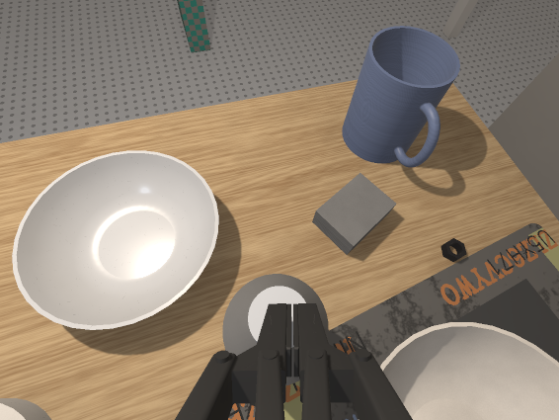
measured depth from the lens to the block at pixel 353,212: 29cm
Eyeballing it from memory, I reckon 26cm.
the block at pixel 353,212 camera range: 29cm
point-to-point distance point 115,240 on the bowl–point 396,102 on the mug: 29cm
